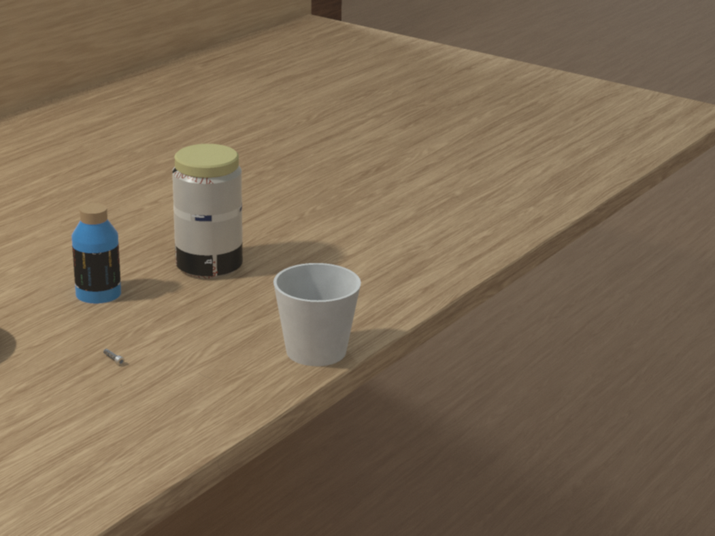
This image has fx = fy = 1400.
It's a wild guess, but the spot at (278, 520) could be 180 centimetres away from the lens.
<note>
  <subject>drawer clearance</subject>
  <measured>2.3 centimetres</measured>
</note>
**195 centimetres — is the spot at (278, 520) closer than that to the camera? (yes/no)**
no

